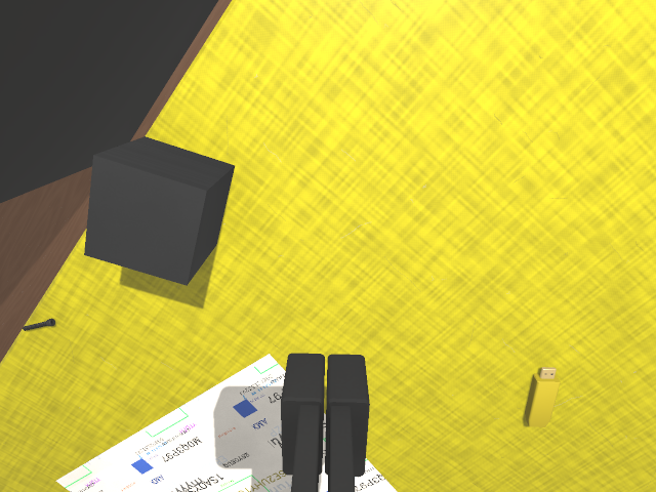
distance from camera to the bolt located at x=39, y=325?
approx. 26.2 centimetres
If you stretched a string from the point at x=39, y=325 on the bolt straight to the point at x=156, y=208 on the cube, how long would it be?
approx. 14.7 centimetres
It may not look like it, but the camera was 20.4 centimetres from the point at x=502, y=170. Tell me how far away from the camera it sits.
20.4 centimetres
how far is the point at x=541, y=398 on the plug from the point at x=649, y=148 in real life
approx. 14.5 centimetres
